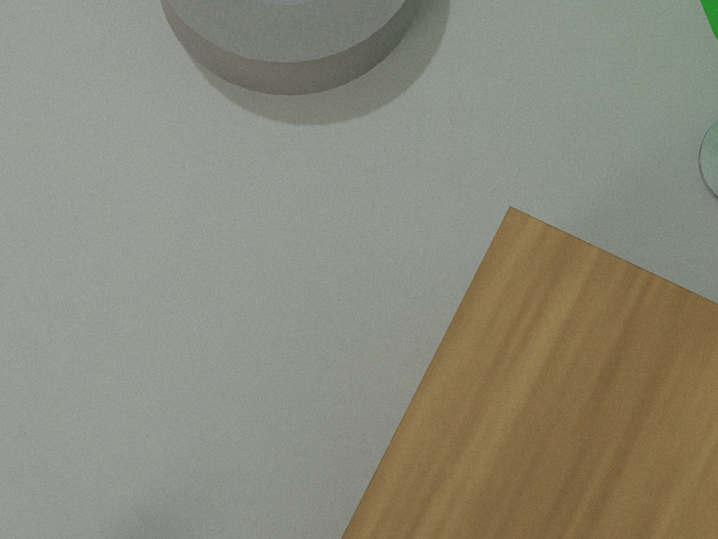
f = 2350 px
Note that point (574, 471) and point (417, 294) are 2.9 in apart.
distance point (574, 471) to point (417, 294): 2.9 in
